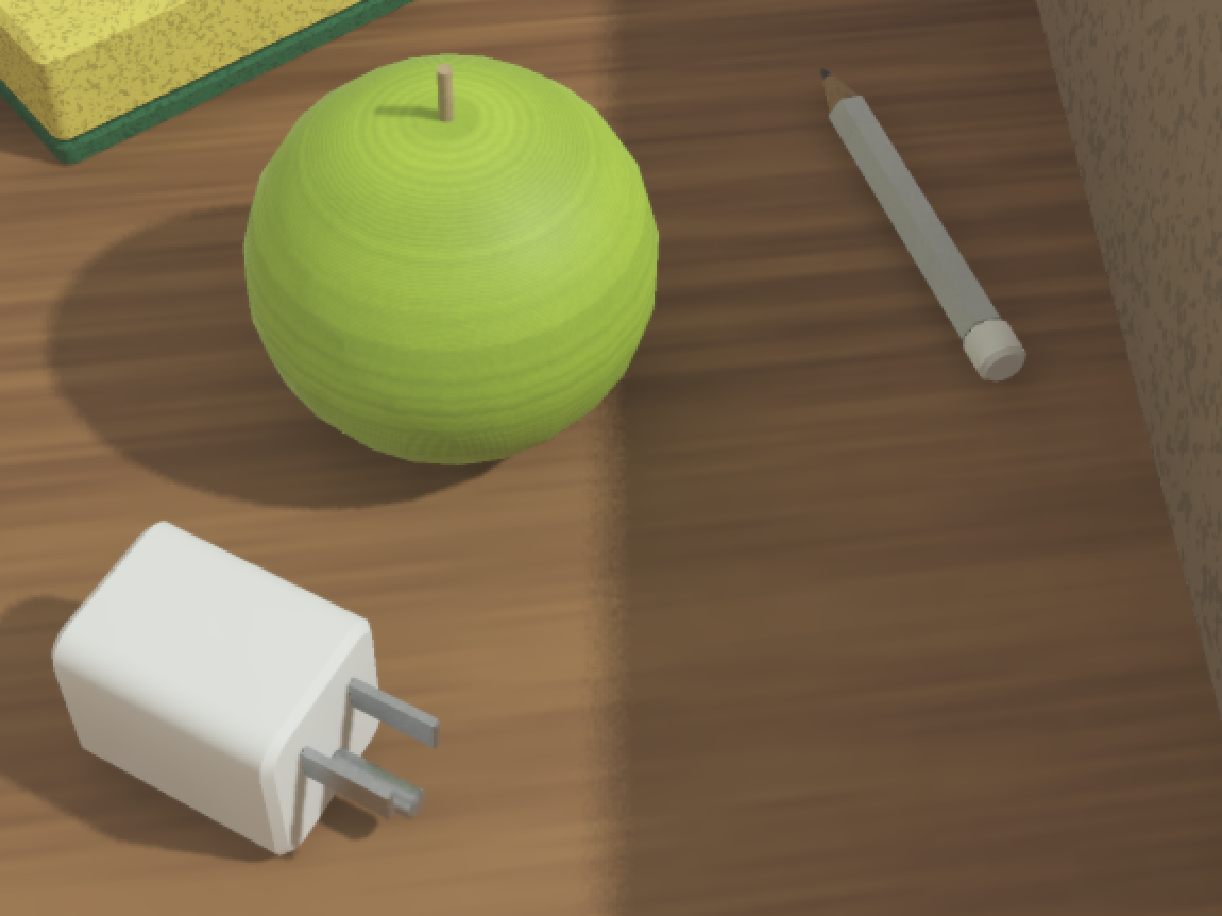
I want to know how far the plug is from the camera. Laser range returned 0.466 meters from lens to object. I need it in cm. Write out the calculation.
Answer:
Depth: about 46.6 cm (your figure)
There's nothing to calculate: the depth is 46.6 cm.
